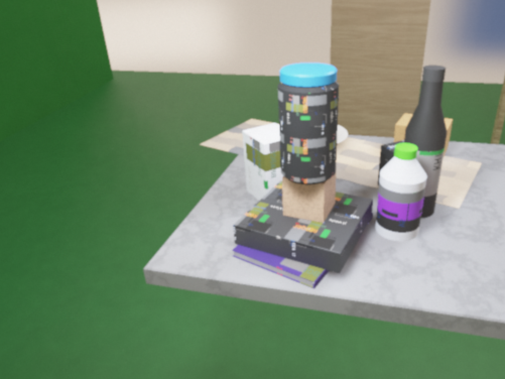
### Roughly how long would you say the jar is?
15.2 cm

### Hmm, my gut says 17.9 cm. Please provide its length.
15.2 cm

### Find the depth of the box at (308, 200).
58 cm

